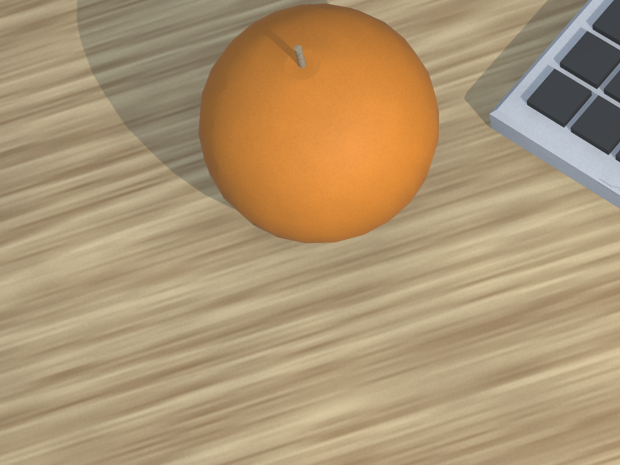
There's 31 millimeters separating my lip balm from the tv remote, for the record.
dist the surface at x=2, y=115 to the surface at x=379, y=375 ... 180 millimeters
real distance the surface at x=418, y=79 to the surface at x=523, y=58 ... 77 millimeters
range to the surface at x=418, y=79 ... 750 millimeters
